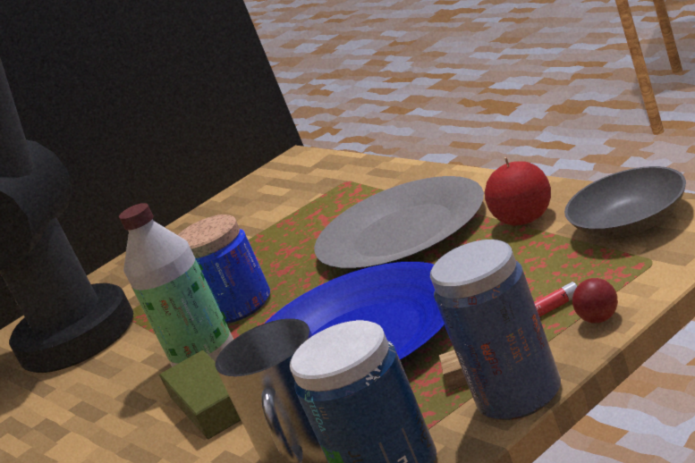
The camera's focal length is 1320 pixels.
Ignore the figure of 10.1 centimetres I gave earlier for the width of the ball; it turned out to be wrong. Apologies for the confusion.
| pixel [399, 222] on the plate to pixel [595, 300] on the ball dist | 40.2 centimetres. |
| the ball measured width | 3.9 centimetres. |
